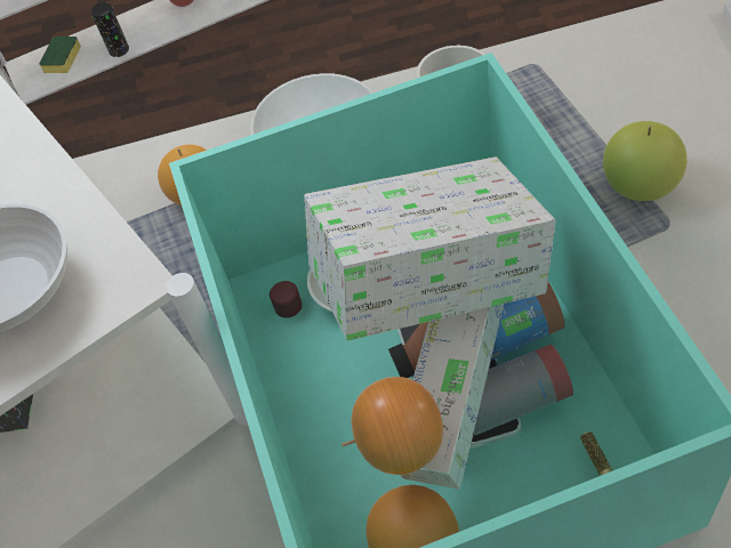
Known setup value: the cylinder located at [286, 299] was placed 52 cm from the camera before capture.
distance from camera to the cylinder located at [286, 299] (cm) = 52
